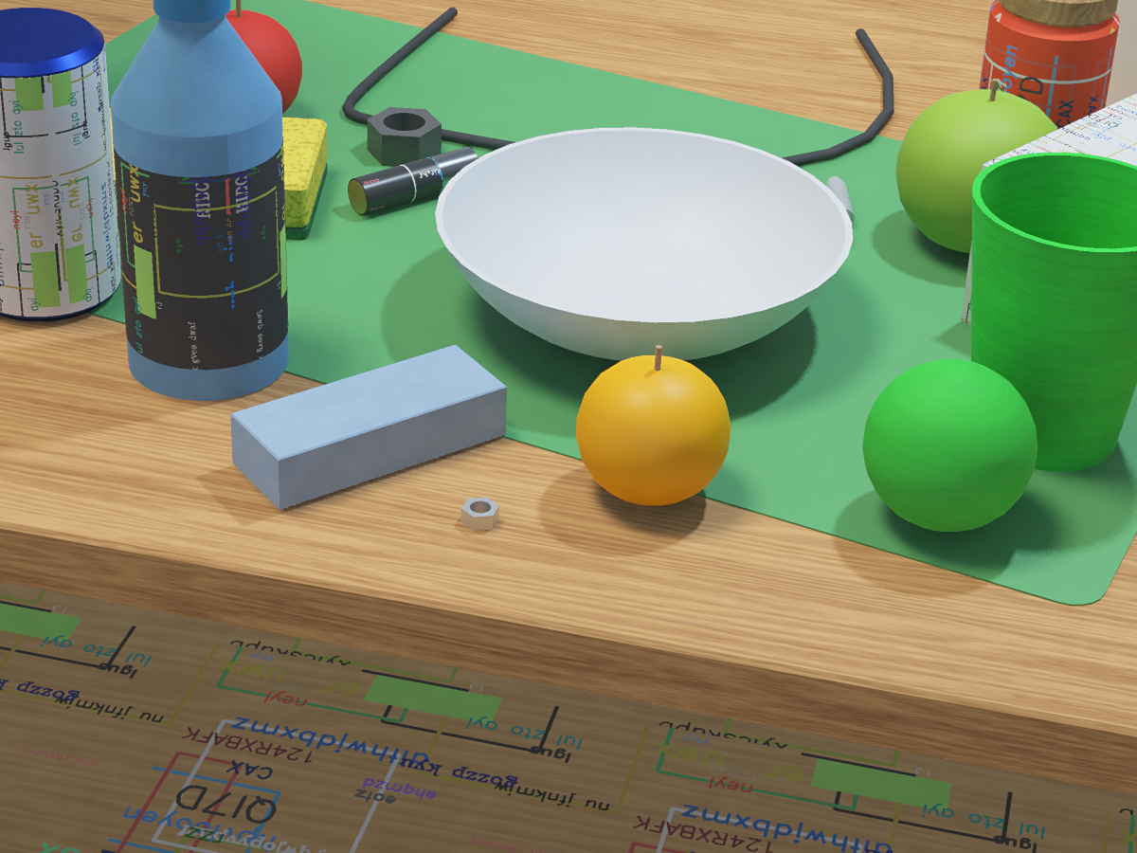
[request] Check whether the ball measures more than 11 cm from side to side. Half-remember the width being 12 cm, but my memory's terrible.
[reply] No
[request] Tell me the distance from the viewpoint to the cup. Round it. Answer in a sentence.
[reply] The cup sits 94 cm from the camera.
